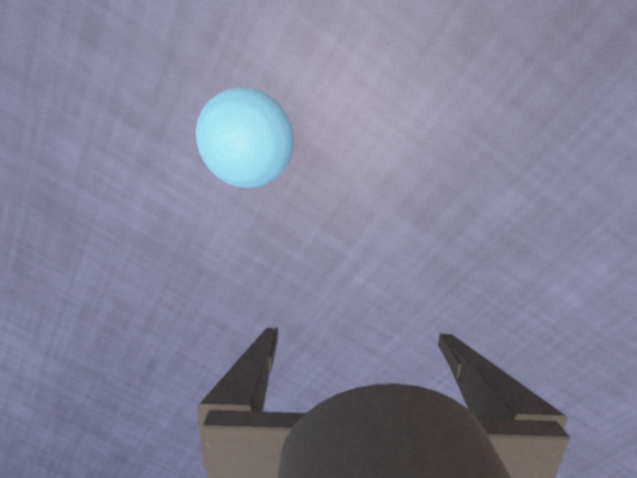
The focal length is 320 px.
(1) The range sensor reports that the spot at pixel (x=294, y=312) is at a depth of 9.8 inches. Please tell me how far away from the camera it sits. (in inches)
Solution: Measured from the camera, the spot at pixel (x=294, y=312) is 9.8 inches away.
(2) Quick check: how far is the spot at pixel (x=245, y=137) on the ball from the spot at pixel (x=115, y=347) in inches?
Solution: A straight line from the spot at pixel (x=245, y=137) on the ball to the spot at pixel (x=115, y=347) would be 9.7 inches long.
